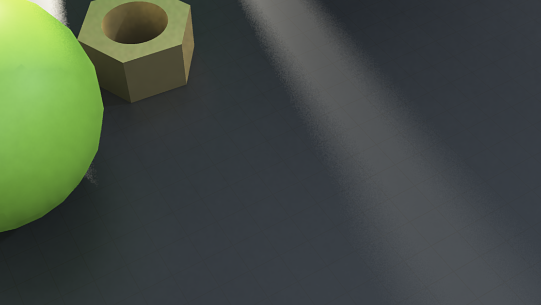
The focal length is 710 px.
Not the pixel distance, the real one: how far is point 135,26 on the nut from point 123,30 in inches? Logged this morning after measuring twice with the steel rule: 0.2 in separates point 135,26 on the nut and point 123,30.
0.2 in.
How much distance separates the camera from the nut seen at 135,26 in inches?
About 11.4 in.
